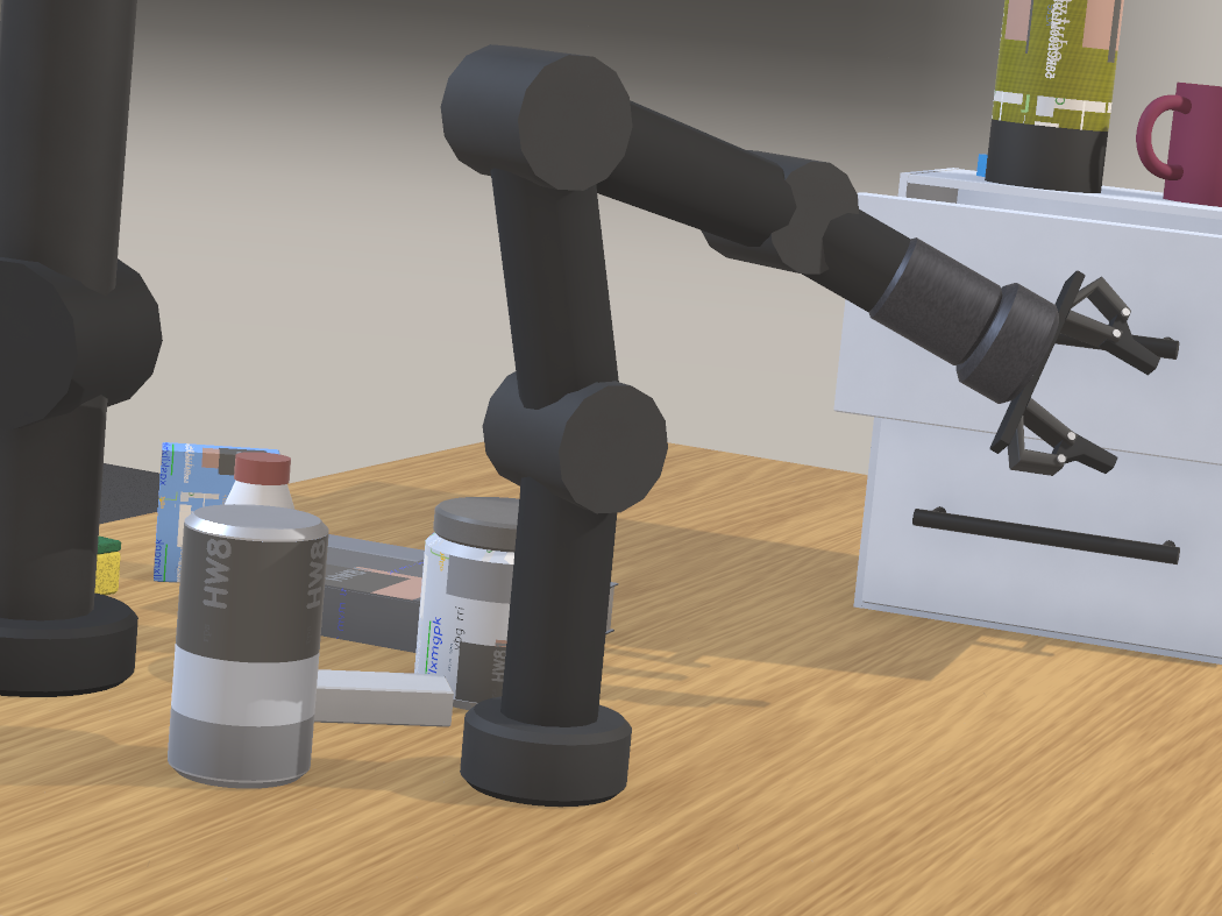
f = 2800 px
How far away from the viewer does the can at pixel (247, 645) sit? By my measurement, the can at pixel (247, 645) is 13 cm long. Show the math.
Actual size ≈ 13.0 cm (from the question)
Endpoints: (236, 787), (258, 506)
Size in pixels = √((258 − 236)² + (787 − 506)²) = 282 px
Depth = focal length × actual size ÷ size in pixels = 2800 × 13.0 ÷ 282 = 129.1 cm
